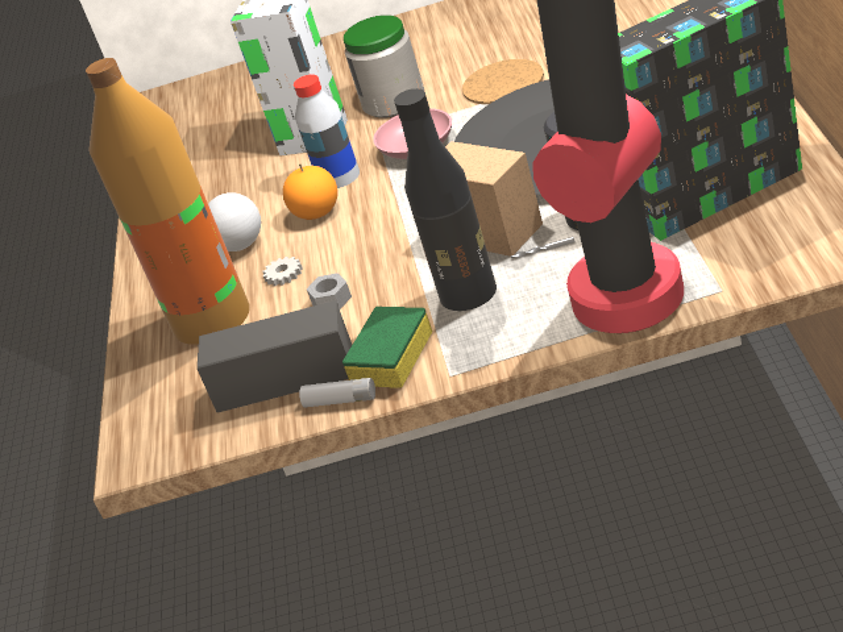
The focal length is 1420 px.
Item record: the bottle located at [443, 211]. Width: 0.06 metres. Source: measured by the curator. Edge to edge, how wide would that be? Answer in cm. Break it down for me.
Real size ≈ 6.0 cm (given)
Answer: 6.0 cm
